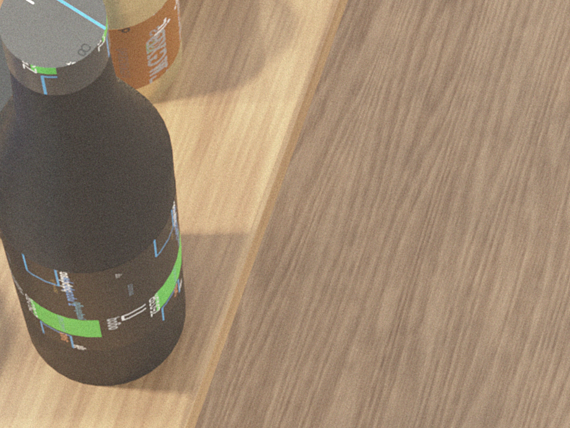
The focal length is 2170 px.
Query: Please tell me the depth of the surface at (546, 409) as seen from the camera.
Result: Approx. 1.601 m.
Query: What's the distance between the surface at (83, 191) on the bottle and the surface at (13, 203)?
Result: Approx. 0.027 m.
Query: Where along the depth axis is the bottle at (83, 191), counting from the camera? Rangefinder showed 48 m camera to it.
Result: That 48 m doesn't fit this picture. I'd estimate 0.656 m.
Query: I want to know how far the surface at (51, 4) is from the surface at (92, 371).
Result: Approx. 0.218 m.
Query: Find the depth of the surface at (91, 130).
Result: Approx. 0.635 m.
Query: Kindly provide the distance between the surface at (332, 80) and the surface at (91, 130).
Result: Approx. 1.076 m.
